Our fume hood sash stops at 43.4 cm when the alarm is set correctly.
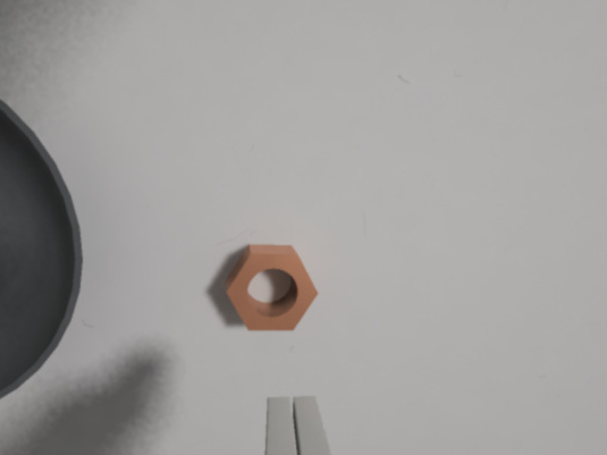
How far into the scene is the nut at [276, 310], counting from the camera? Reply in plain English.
22.4 cm or so.
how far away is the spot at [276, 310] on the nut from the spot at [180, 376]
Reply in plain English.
Somewhere around 6.6 cm.
